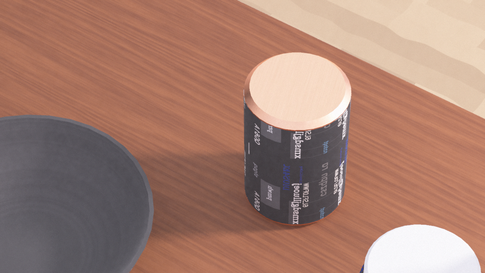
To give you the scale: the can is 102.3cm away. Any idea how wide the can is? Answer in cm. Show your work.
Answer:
Distance from the camera ≈ 102.3 cm (given)
Edges: (244, 138), (348, 138)
Apparent size = 348 − 244 = 104 px
Focal length ≈ 1470 px
Actual size = distance from the camera × apparent size / focal length = 102.3 × 104 / 1470 = 7.2 cm
